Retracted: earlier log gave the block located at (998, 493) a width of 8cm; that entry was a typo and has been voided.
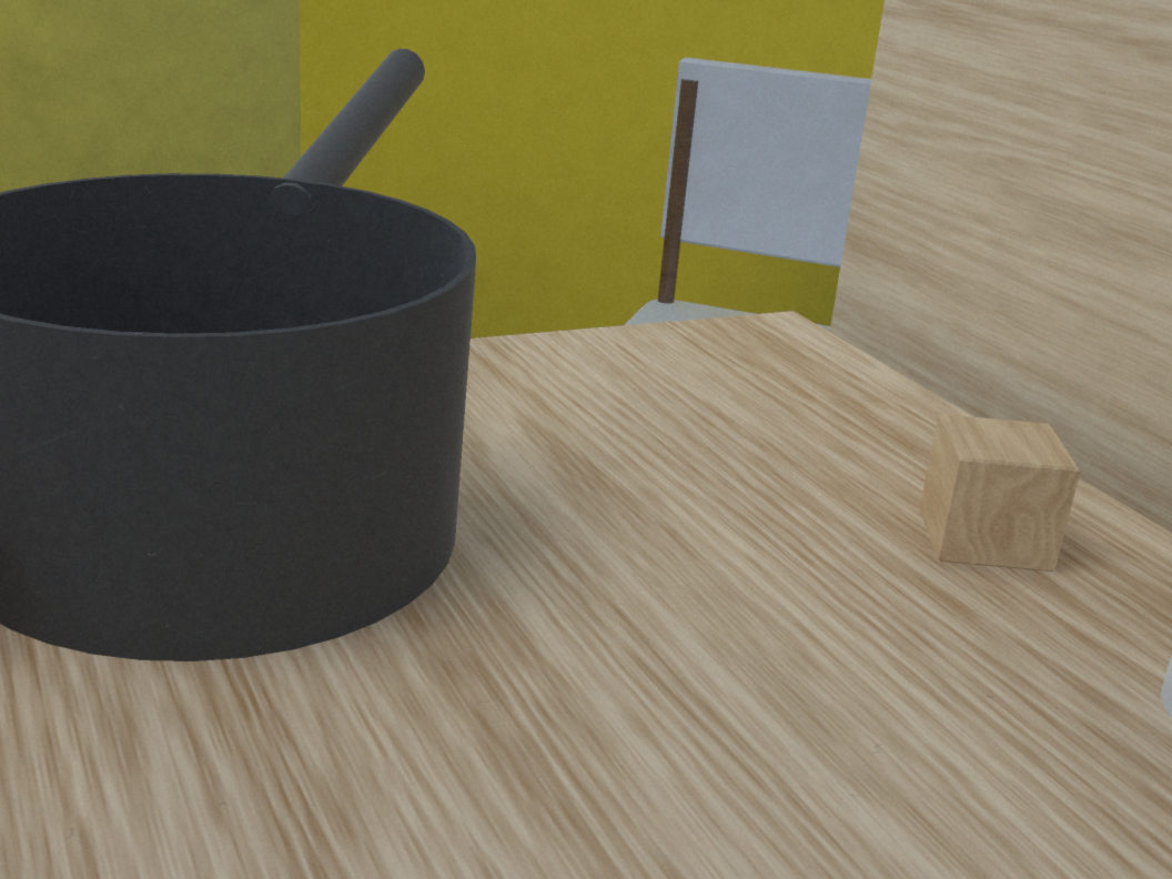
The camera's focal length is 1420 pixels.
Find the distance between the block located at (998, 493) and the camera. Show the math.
Real size ~ 5.9 cm
Endpoints: (924, 486), (1072, 499)
Apparent size = sqrt((1072 - 924)**2 + (499 - 486)**2) = 149 px
Depth = focal length * real size / apparent size = 1420 * 5.9 / 149 = 56.2 cm
